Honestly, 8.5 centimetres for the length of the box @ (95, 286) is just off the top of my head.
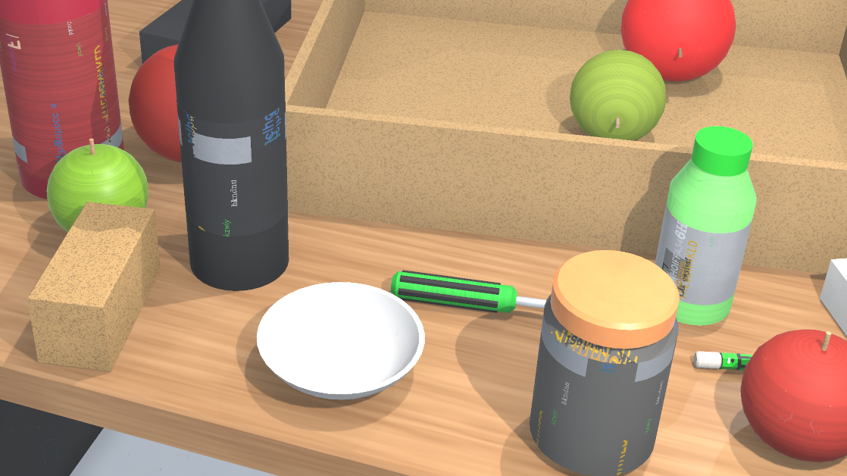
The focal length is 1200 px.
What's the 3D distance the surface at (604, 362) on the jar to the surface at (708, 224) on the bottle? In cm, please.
Around 14.3 centimetres.
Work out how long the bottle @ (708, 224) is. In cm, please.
It's 11.6 centimetres long.
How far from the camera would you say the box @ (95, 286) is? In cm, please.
Approximately 63.4 centimetres.
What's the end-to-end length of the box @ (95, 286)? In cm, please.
It measures roughly 10 centimetres.
